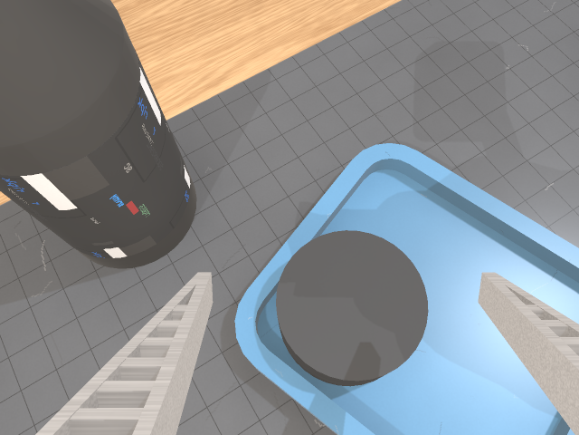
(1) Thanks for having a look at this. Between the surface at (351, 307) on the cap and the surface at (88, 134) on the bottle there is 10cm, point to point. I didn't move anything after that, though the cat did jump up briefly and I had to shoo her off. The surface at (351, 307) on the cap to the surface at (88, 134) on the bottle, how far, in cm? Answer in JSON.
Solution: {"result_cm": 10}
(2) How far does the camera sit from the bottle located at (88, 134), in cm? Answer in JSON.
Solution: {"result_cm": 12.5}
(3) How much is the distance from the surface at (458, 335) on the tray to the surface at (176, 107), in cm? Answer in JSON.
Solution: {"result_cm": 95.9}
